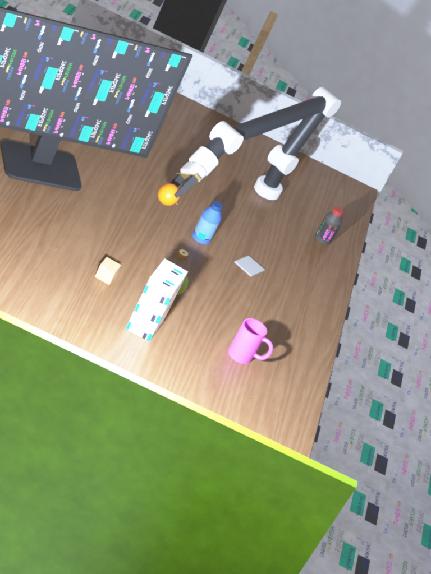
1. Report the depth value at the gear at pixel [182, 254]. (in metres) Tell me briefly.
Depth: 3.82 m.
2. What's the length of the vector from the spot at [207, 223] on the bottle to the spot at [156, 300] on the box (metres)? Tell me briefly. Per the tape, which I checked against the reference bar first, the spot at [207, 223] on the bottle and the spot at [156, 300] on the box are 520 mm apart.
Straight line: 0.52 m.
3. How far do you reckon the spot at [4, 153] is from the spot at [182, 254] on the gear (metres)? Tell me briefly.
It comes to 0.57 m.
